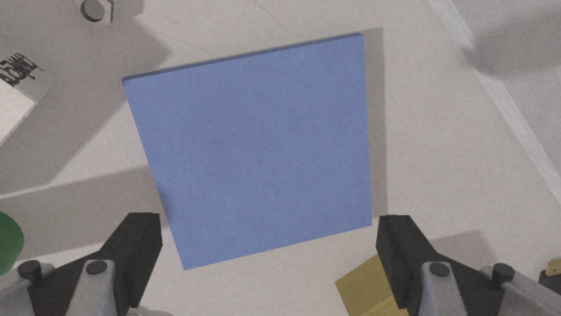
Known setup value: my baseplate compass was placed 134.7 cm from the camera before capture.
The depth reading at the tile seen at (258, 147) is 20 cm.
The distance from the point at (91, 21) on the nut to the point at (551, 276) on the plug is 31.1 cm.
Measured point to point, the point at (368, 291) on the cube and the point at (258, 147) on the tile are 10.5 cm apart.
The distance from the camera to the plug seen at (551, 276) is 28.4 cm.
